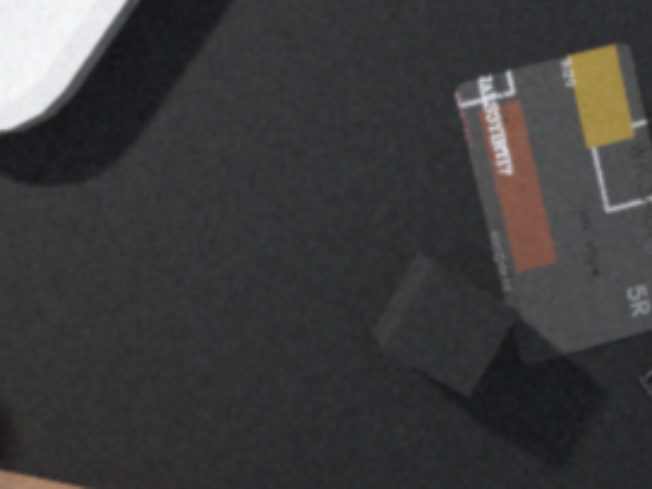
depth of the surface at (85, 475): 28.5 cm.
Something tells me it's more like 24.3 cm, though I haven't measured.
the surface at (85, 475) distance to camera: 28.5 cm.
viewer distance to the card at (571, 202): 28.6 cm.
